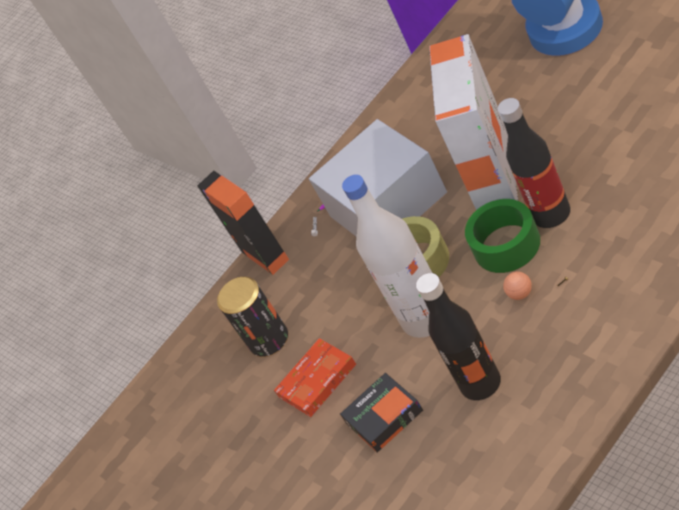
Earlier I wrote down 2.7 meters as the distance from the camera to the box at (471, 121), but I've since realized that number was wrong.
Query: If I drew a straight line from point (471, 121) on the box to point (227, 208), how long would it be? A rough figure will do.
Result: around 0.4 meters
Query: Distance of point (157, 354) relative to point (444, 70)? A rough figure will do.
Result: around 0.6 meters
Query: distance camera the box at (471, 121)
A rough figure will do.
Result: around 1.9 meters
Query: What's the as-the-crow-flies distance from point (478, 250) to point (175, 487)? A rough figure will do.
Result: around 0.6 meters
